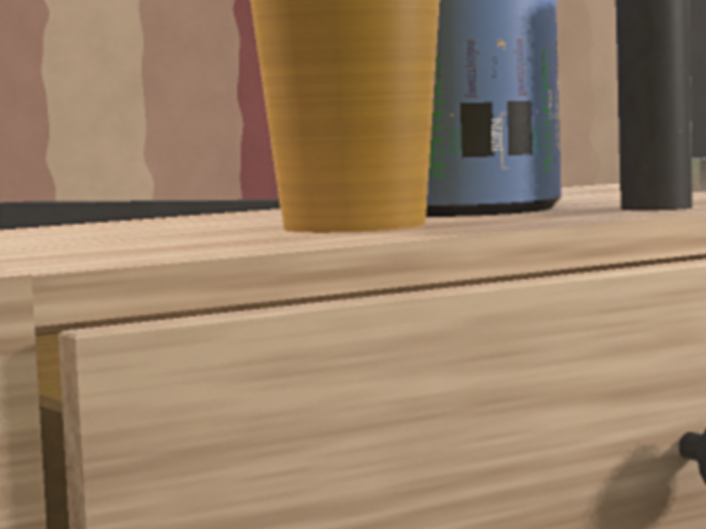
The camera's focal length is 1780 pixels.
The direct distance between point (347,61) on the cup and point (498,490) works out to 153 mm.
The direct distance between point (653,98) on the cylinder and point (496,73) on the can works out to 59 mm.
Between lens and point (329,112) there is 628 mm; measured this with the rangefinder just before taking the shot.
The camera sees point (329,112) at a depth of 628 mm.
